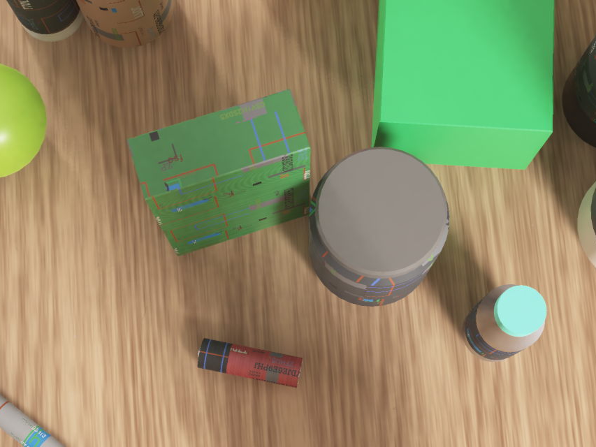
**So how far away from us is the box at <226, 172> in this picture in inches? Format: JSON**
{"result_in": 25.9}

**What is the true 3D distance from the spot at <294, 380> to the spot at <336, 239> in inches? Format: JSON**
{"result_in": 5.1}

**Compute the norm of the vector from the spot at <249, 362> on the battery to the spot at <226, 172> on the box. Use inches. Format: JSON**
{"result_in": 7.1}

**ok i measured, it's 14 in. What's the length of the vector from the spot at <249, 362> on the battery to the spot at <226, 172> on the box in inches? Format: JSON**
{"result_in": 14}

